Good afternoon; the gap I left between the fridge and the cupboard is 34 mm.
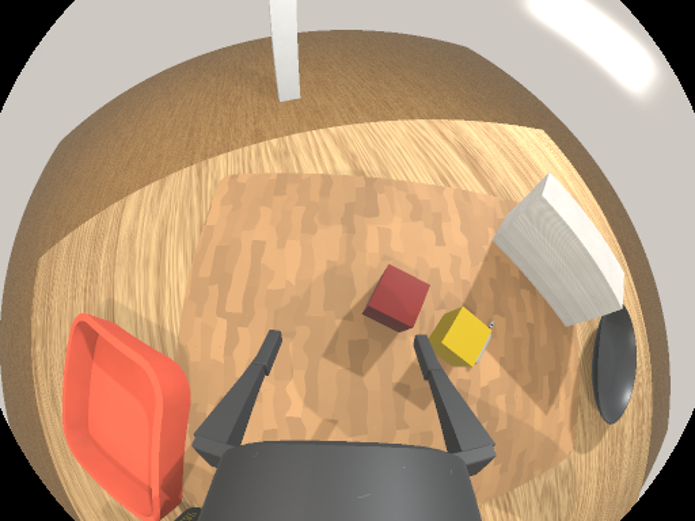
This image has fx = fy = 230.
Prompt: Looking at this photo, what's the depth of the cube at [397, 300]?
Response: 158 mm

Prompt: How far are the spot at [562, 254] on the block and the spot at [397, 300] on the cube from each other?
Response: 175 mm

